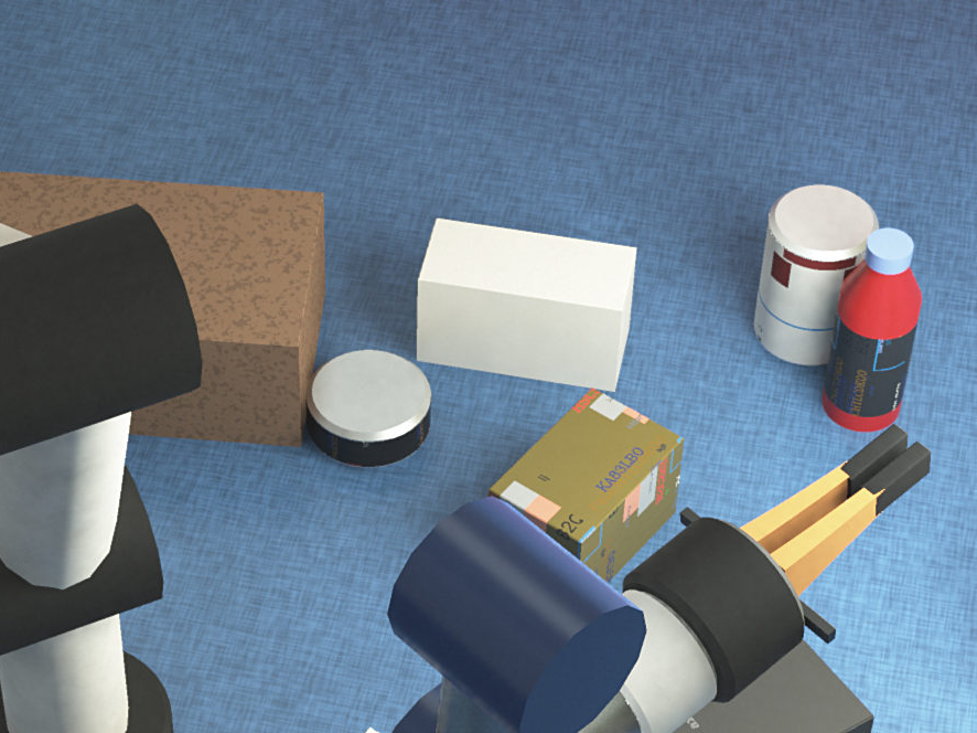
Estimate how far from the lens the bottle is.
approx. 1.92 metres
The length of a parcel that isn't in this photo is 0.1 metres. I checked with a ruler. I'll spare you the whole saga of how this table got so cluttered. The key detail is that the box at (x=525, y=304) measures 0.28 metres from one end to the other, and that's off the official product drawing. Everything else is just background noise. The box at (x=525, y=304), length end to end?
0.28 metres
